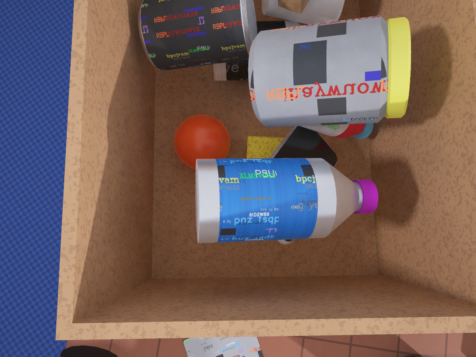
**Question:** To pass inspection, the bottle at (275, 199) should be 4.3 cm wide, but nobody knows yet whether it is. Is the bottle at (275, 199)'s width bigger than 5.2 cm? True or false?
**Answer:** true

